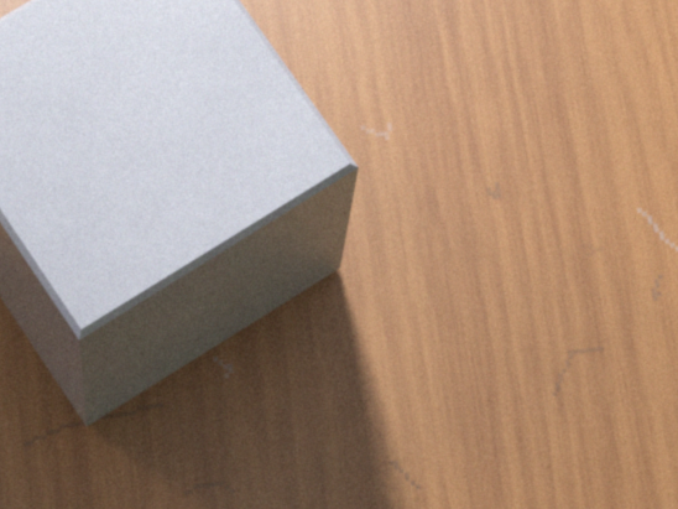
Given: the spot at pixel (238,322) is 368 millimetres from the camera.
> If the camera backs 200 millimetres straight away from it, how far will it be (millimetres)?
568 millimetres
